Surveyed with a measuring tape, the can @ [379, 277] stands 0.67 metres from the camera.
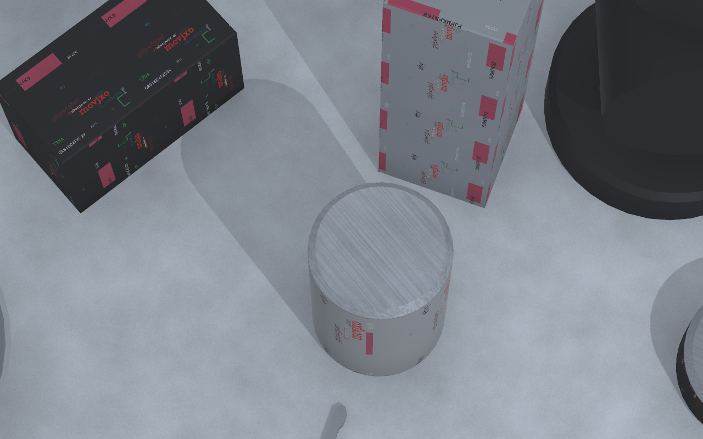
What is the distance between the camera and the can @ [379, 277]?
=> It's 0.67 metres.
